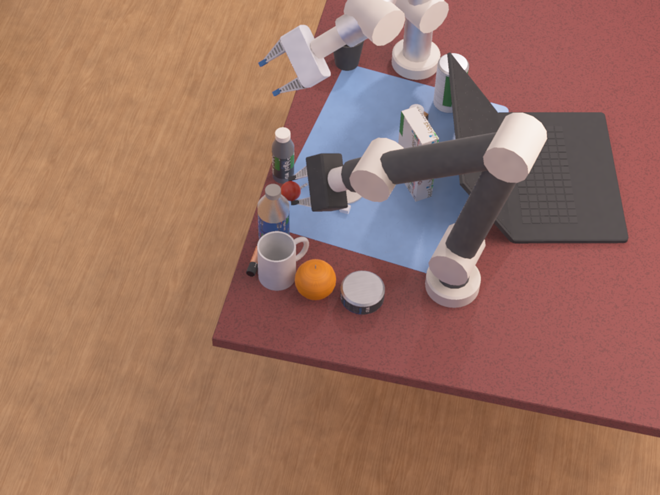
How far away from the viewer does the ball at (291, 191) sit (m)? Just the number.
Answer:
2.61
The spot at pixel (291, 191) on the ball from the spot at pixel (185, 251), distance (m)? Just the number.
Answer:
0.87
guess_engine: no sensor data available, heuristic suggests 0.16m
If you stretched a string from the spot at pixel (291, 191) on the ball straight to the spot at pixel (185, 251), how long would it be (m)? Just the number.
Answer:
0.87
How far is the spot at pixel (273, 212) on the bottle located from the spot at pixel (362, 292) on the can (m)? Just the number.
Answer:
0.23
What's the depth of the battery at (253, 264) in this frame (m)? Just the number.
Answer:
2.62
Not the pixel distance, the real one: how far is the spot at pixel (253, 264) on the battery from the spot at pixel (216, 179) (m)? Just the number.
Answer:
0.99
